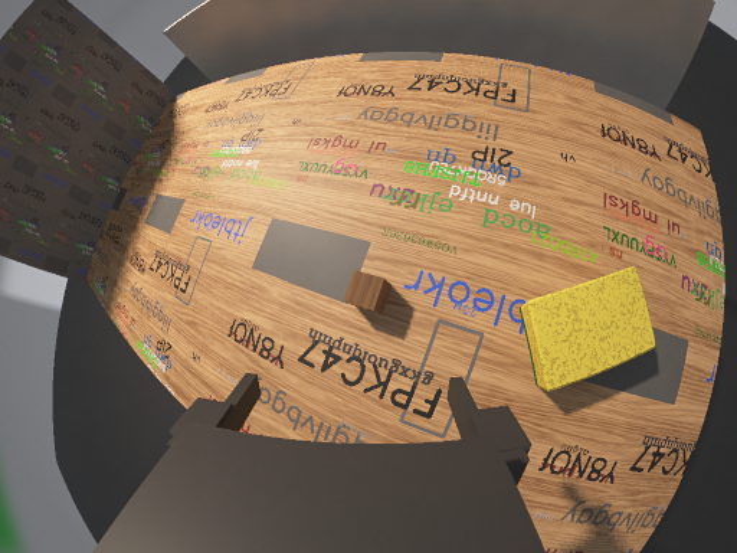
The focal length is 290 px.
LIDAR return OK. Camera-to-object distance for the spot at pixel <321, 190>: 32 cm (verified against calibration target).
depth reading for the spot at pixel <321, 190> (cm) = 32
